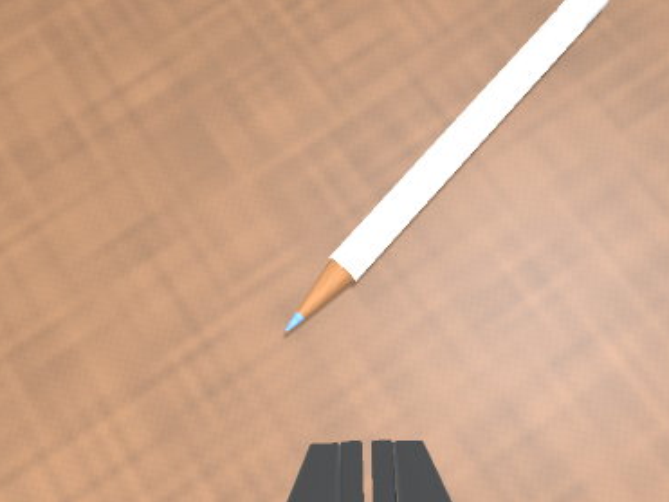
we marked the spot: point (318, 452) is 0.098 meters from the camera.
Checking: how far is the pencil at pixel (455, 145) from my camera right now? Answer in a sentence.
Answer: Seen from the camera, the pencil at pixel (455, 145) lies at a depth of 0.206 meters.
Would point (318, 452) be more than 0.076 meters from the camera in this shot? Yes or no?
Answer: Yes
